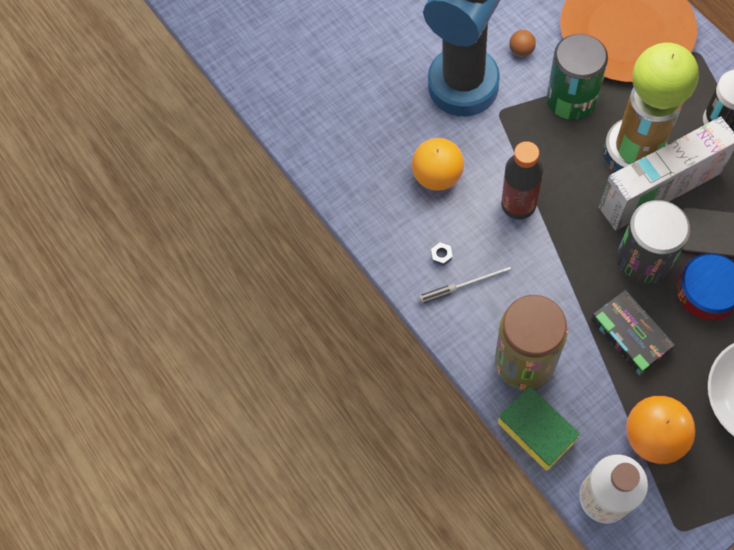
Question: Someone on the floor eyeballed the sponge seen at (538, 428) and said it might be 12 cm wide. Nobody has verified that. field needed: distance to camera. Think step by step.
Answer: True size ≈ 8.6 cm
Edges: (512, 402), (563, 452)
Apparent size = √((563 - 512)² + (452 - 402)²) = 71 px
Focal length ≈ 900 px
Depth = focal length · true size / apparent size = 900 · 8.6 / 71 = 109.0 cm
